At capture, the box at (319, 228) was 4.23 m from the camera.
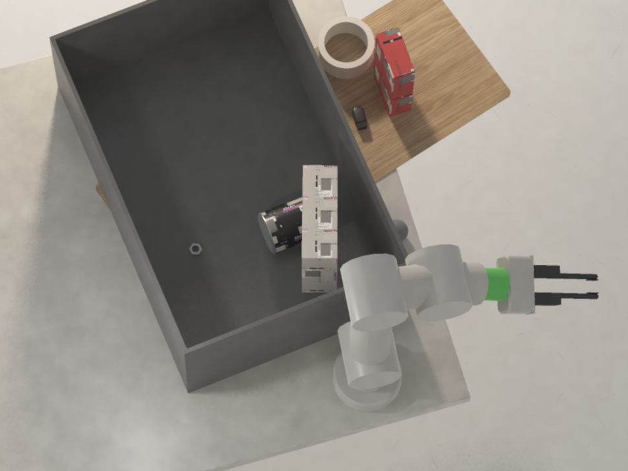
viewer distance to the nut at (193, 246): 4.39 m
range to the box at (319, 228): 4.23 m
